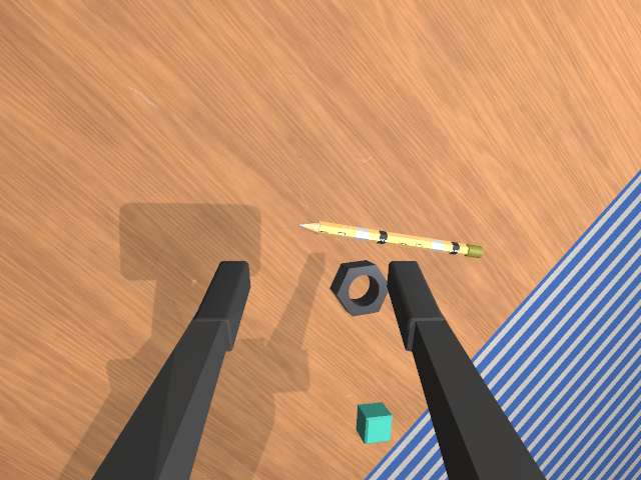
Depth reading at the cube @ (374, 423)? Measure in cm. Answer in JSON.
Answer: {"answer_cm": 26.1}
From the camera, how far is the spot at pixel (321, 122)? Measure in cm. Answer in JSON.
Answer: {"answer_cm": 24.3}
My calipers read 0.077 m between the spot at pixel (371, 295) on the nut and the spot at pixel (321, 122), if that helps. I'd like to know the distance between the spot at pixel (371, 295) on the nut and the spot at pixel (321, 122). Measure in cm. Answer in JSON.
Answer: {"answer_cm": 7.7}
